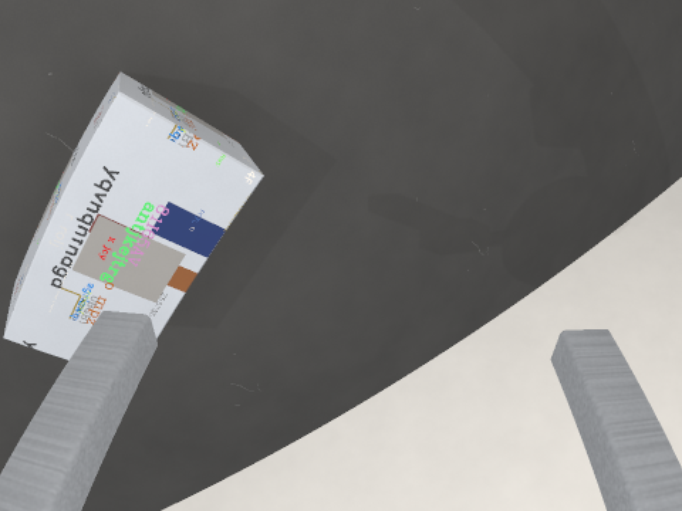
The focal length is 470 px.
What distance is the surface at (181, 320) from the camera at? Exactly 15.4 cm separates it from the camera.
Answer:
The depth is 15.4 cm.
